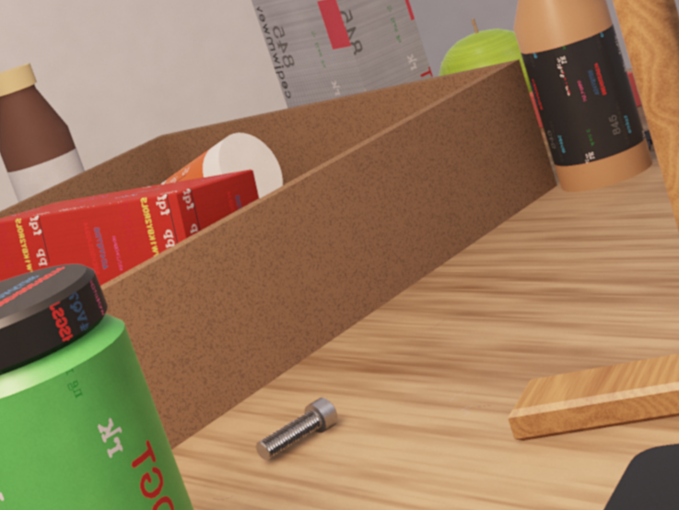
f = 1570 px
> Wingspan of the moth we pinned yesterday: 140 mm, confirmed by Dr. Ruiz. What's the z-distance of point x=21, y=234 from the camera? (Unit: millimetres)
763
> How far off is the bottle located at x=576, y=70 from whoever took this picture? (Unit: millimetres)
836
